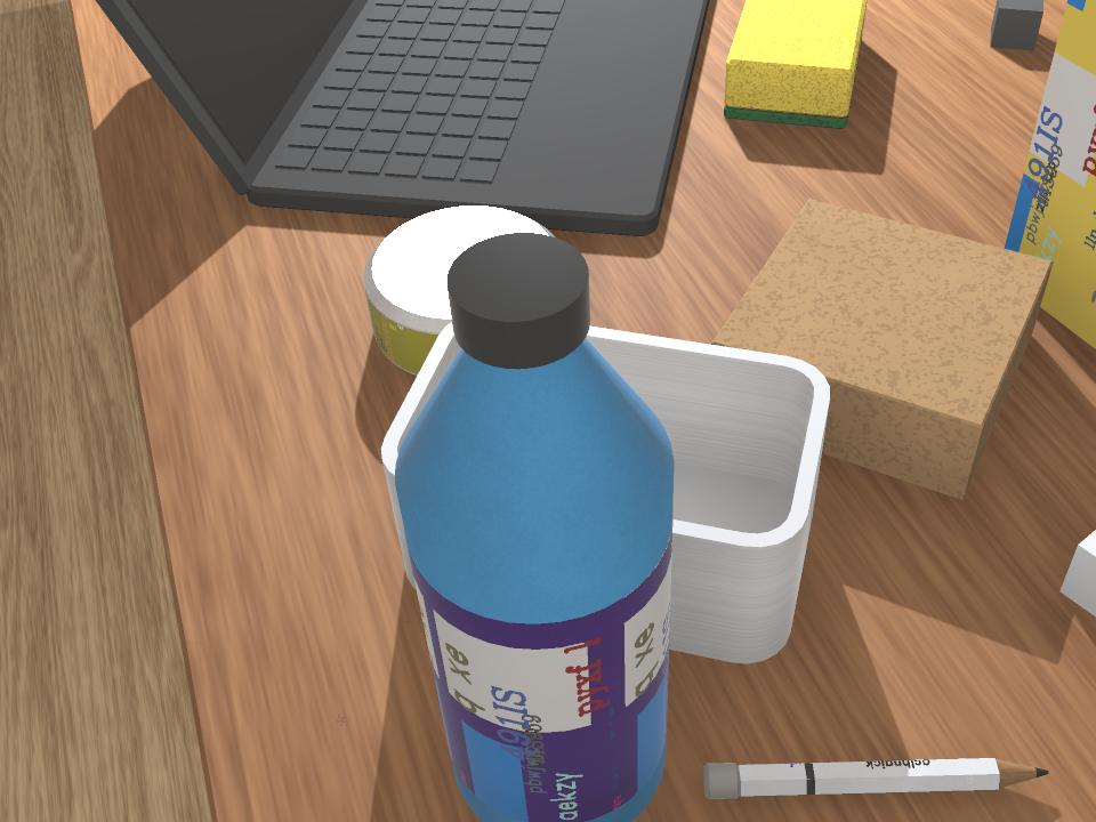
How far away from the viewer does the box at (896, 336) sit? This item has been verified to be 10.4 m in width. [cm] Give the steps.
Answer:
10.4 m can't be right, so I'll go by the picture.
True size ≈ 10.4 cm
Opposite edges: (747, 292), (1010, 382)
Apparent size = √((1010 - 747)² + (382 - 292)²) = 278 px
Focal length ≈ 1250 px
Distance = focal length · true size / apparent size = 1250 · 10.4 / 278 = 46.8 cm
